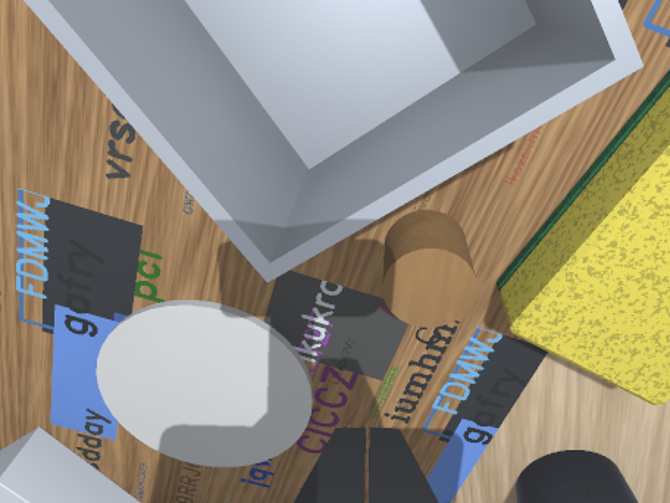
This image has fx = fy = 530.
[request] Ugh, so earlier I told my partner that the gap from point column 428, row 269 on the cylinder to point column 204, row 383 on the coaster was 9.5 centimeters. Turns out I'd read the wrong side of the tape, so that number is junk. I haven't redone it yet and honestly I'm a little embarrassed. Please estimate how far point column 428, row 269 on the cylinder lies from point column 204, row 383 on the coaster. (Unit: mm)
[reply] 123 mm
